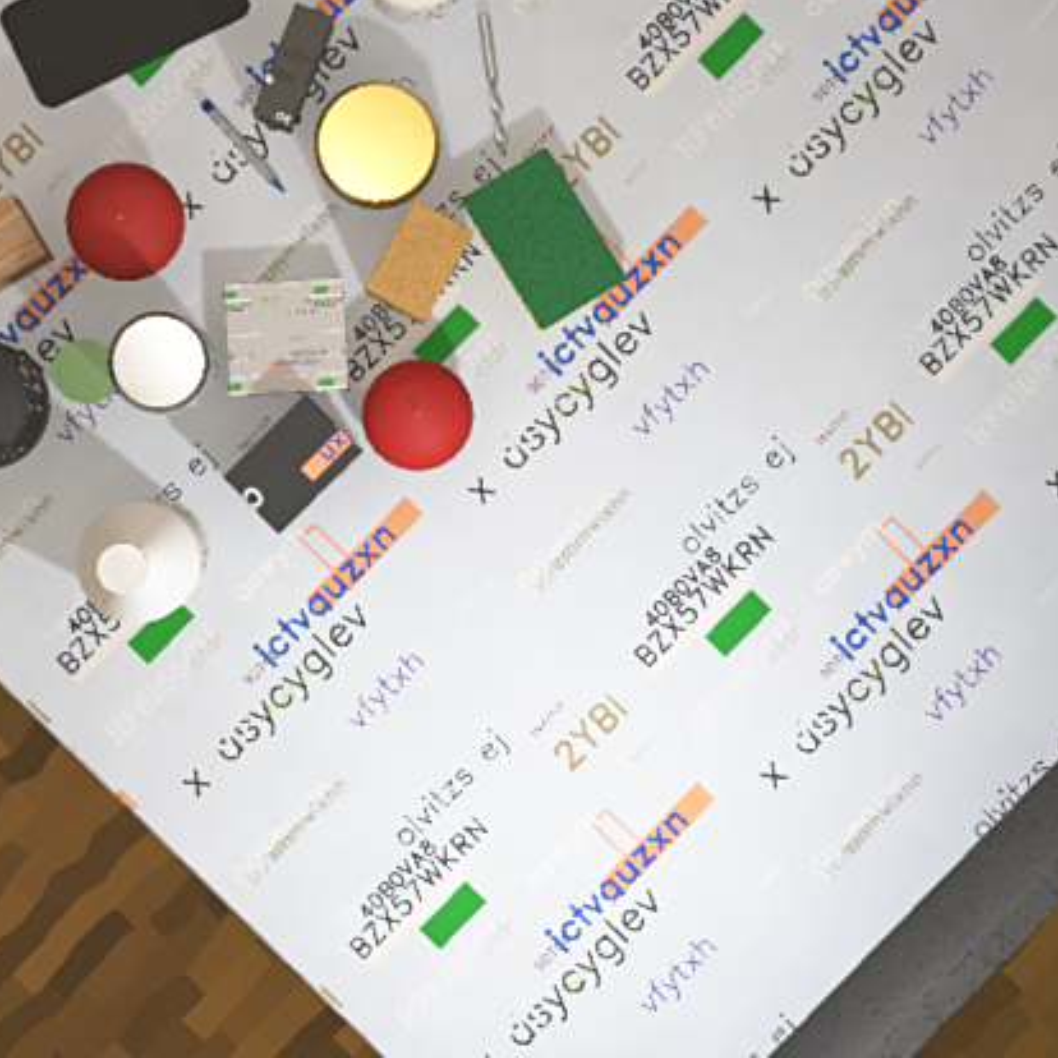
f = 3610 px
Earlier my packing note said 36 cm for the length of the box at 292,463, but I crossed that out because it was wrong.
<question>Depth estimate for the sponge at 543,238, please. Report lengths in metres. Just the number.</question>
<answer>2.43</answer>
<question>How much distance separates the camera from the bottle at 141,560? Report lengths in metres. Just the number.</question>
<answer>2.15</answer>
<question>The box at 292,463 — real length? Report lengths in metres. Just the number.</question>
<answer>0.08</answer>
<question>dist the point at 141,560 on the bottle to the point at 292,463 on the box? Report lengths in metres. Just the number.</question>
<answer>0.27</answer>
